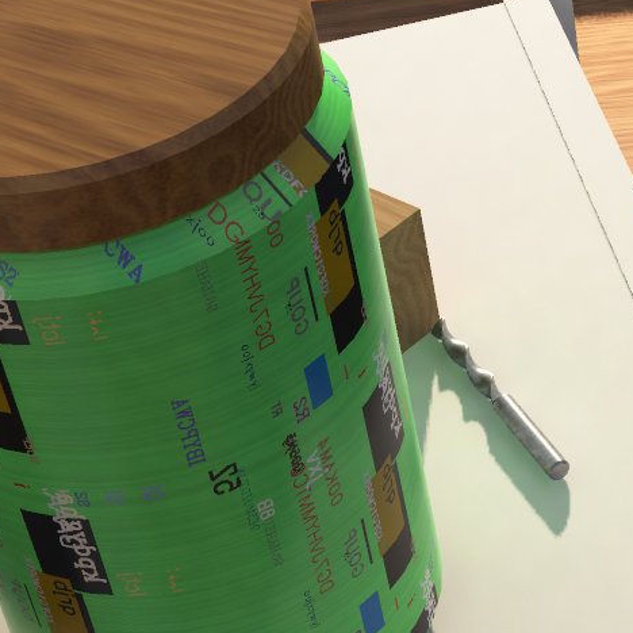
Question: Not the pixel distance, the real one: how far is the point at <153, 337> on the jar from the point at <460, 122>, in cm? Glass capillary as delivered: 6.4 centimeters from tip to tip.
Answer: 25

